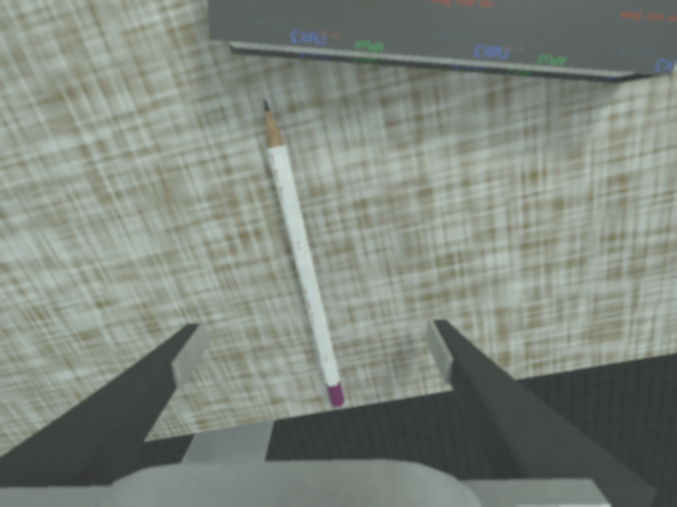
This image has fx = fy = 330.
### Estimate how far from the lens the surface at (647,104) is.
The surface at (647,104) sits about 11.9 centimeters away.

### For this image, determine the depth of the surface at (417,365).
That's 16.1 centimeters.

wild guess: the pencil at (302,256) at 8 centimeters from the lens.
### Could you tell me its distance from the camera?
The depth is 13.5 centimeters.

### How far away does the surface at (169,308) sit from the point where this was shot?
Around 15.2 centimeters.

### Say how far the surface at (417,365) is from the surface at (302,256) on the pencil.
Somewhere around 8 centimeters.

